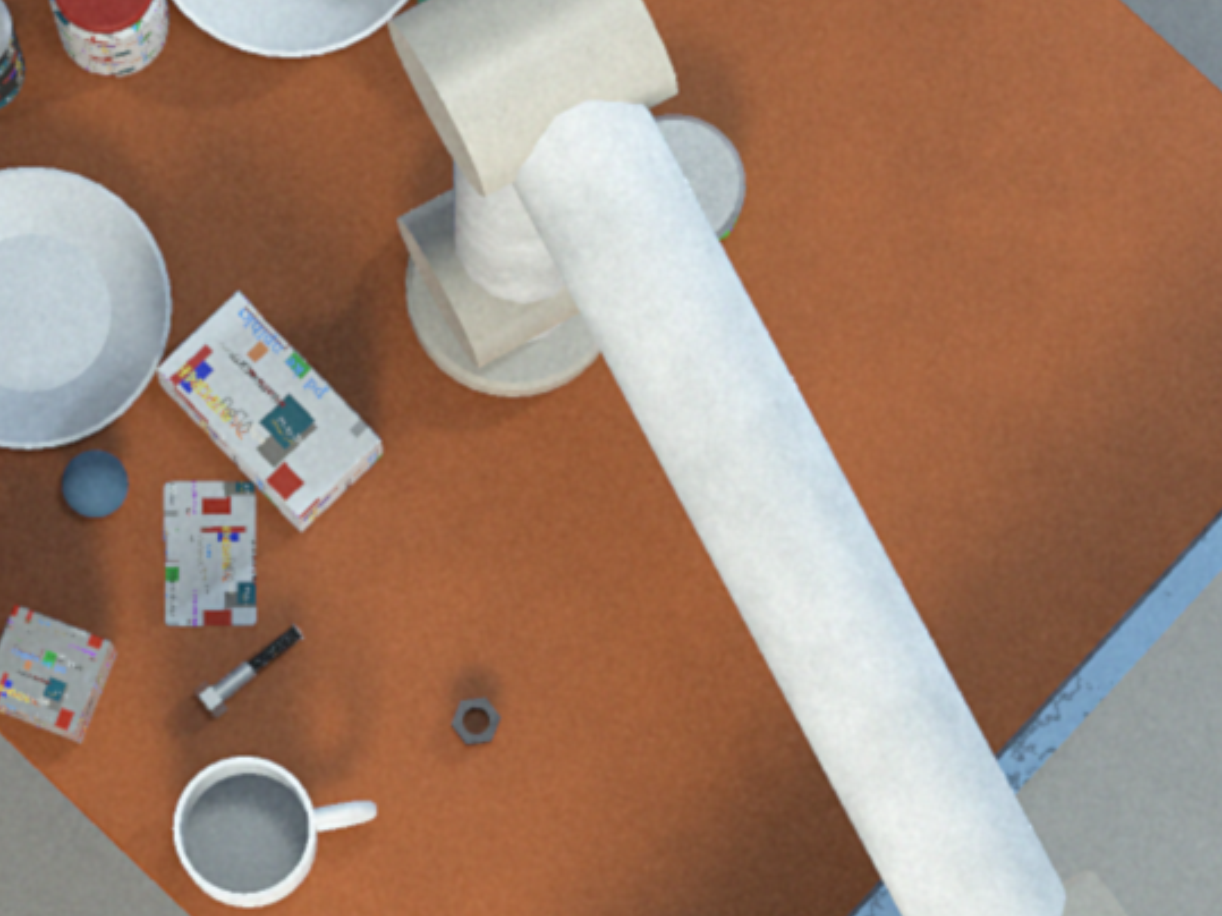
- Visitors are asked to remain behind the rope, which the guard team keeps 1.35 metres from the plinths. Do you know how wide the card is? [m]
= 0.05
